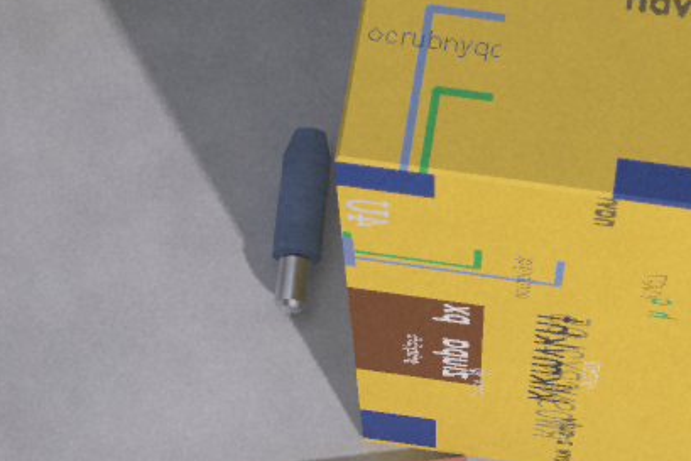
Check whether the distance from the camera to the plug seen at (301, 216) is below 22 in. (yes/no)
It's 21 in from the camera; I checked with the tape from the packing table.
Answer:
yes
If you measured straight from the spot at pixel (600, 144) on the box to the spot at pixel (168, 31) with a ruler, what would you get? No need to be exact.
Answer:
I get 8 in.
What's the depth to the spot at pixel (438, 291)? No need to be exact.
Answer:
The depth is 17 in.
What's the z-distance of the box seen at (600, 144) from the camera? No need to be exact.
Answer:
15 in.
